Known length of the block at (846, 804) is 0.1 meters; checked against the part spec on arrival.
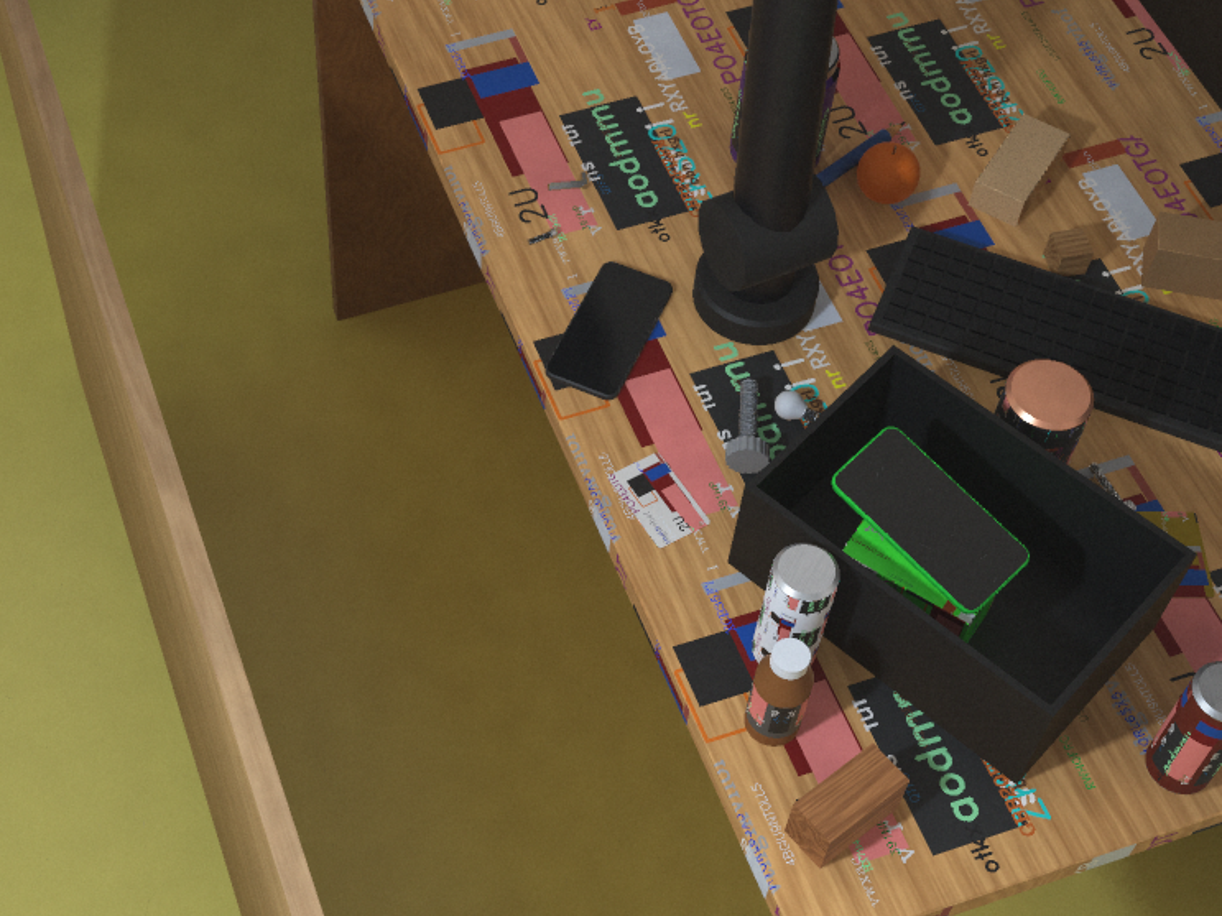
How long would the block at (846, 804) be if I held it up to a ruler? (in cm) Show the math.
Physical size ≈ 10.0 cm (your figure)
There's nothing to calculate: the length is 10.0 cm.
